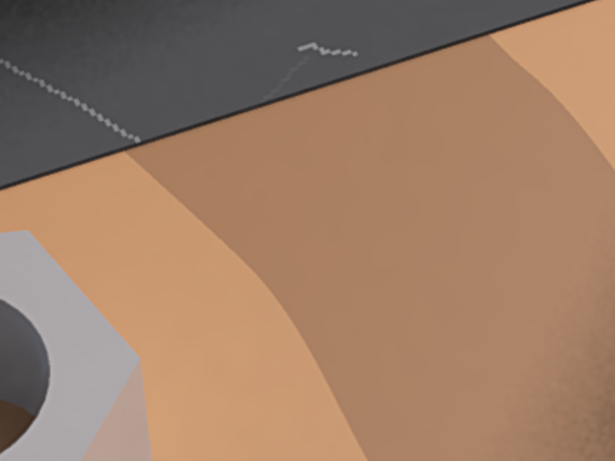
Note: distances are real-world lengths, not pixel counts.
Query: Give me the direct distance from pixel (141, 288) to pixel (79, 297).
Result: 2.3 centimetres
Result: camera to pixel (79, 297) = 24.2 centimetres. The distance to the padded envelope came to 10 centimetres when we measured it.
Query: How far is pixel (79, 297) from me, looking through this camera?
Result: It's 24.2 centimetres away.
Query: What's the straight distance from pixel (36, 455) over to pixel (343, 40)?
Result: I get 7.5 centimetres.
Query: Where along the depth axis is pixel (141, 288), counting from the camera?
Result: The depth is 26.5 centimetres.
